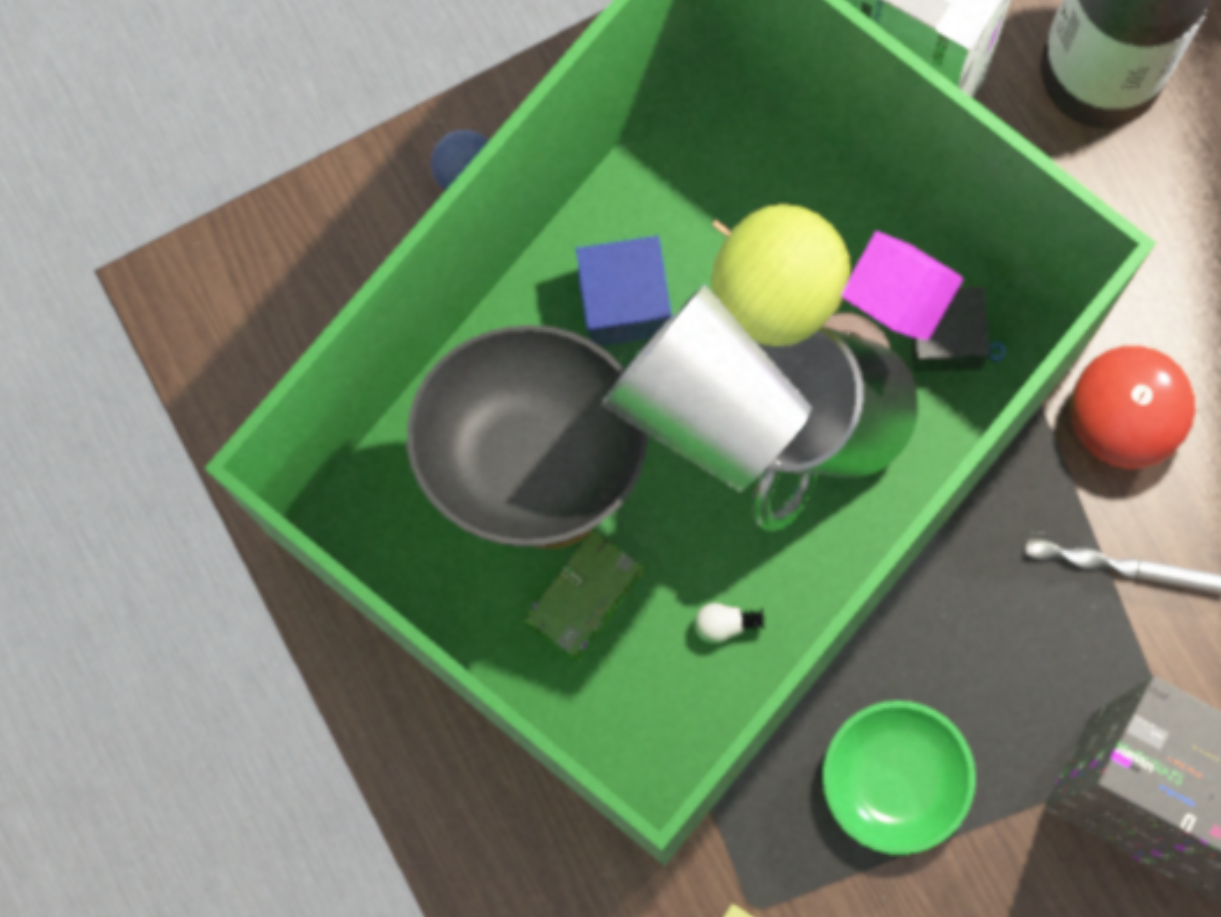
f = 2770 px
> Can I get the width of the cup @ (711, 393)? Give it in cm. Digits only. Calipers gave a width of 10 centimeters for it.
10
